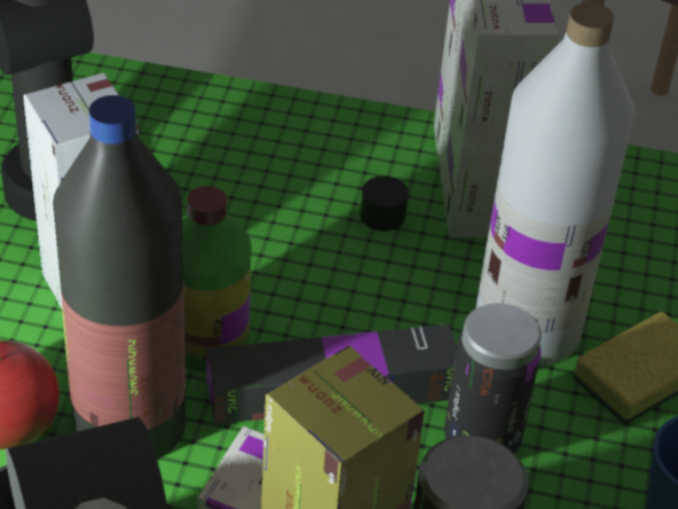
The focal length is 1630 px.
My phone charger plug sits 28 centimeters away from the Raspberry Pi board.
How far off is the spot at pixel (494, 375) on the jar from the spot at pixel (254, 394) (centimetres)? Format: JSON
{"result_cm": 19}
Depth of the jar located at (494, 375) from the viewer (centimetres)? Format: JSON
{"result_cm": 118}
